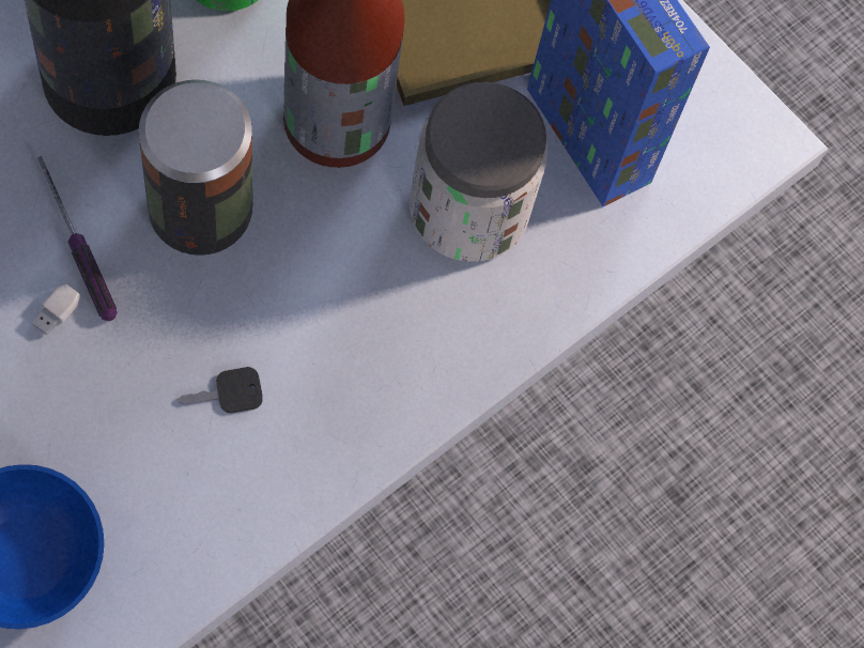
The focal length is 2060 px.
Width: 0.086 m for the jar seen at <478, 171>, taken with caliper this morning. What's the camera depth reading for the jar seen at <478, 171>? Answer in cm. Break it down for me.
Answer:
Actual span ≈ 8.6 cm (from the question)
Endpoints: (417, 154), (538, 189)
Span in the image = √((538 - 417)² + (189 - 154)²) = 126 px
Depth = focal length × actual span / span in the image = 2060 × 8.6 / 126 = 140.6 cm
